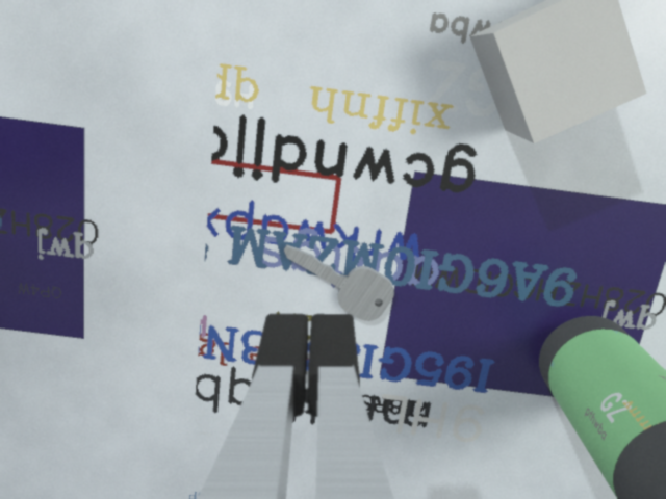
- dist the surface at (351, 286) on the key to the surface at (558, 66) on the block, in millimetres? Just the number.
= 128
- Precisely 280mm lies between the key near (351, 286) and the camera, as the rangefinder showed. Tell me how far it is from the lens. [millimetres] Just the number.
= 280
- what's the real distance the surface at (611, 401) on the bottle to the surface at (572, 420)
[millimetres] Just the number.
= 28
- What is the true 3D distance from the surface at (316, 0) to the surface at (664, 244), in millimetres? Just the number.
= 188
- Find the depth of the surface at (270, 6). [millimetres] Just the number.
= 248
